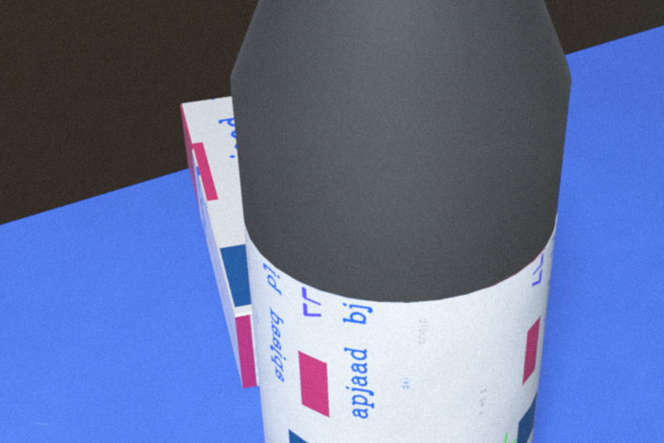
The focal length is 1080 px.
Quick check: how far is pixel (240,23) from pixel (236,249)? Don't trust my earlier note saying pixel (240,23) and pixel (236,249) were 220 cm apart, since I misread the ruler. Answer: Approx. 190 cm.
